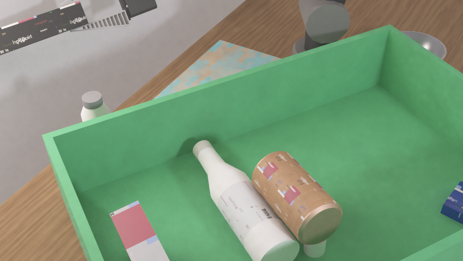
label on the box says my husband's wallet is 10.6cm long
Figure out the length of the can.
around 13.3cm
